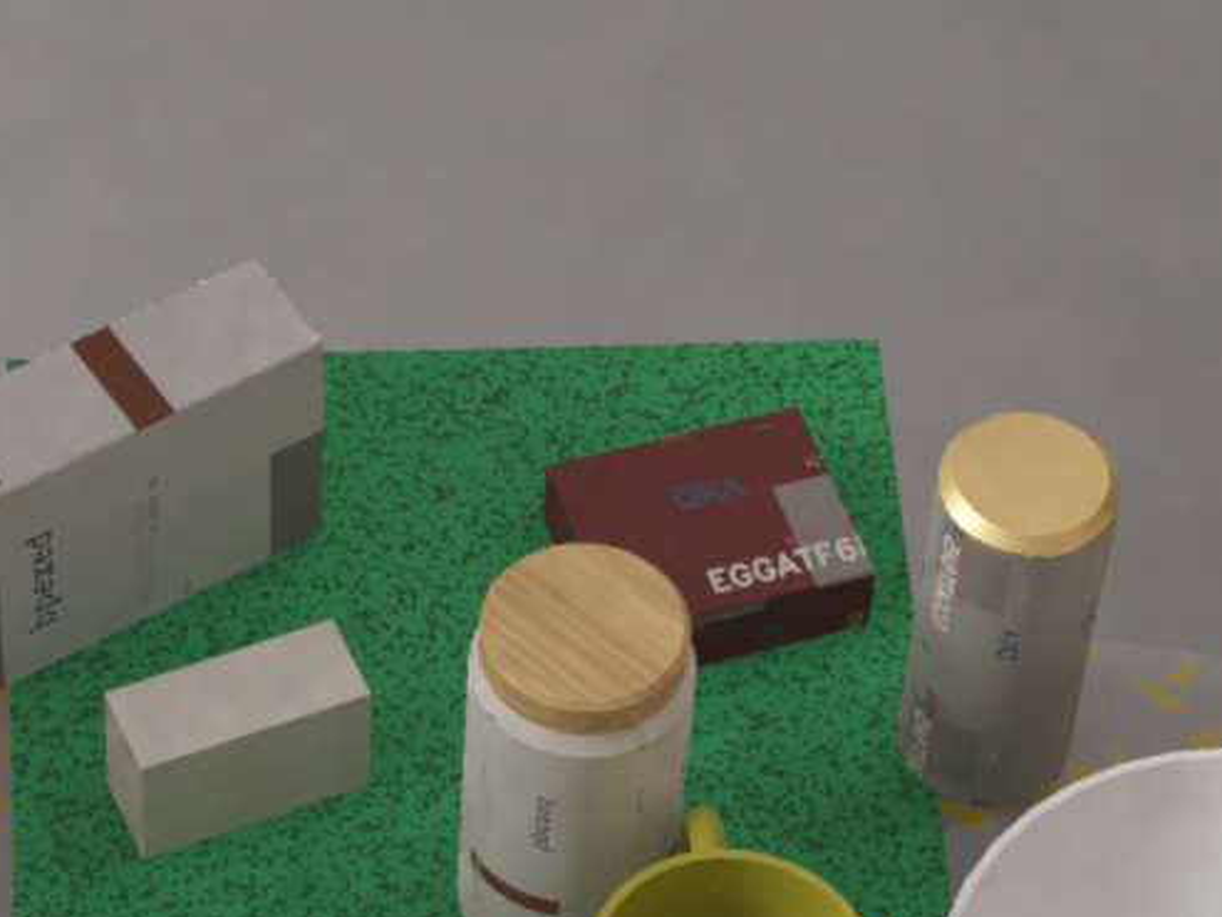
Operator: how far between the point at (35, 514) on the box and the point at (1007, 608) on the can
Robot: 0.29 metres
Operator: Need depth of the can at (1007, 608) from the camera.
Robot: Roughly 1.58 metres.
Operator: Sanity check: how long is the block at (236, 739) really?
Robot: It's about 0.08 metres long.
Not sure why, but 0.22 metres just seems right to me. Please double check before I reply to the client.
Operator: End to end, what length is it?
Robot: close to 0.08 metres
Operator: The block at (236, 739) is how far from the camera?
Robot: 1.61 metres, roughly.
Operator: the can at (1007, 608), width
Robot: That'd be about 0.05 metres.
